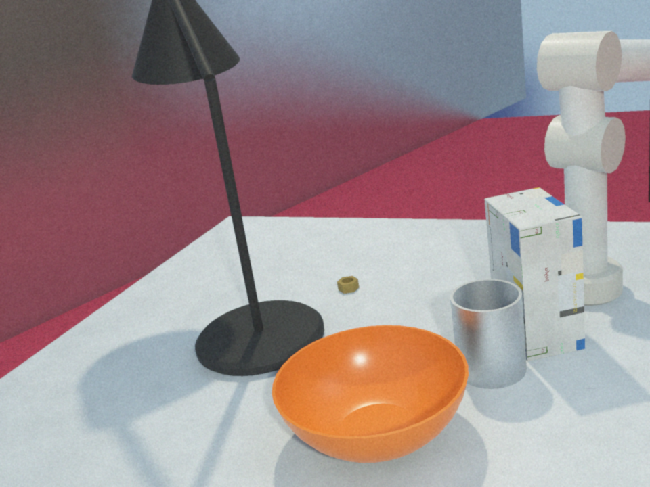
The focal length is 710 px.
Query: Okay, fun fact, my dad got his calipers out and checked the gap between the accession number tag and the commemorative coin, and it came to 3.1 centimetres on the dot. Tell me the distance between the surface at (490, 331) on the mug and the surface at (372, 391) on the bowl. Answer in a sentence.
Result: That's roughly 13.7 centimetres.
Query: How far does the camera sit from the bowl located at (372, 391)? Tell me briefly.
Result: Looks like 73.1 centimetres.
